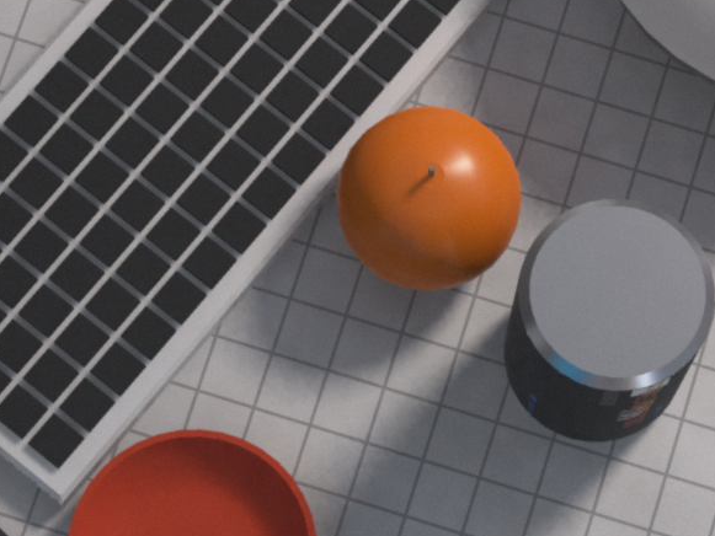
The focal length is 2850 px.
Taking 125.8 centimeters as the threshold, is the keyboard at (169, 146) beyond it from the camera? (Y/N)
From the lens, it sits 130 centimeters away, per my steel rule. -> Y
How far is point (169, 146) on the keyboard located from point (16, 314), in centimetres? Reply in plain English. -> 10.3 centimeters
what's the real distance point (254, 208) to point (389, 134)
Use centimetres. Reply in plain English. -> I get 8.2 centimeters.
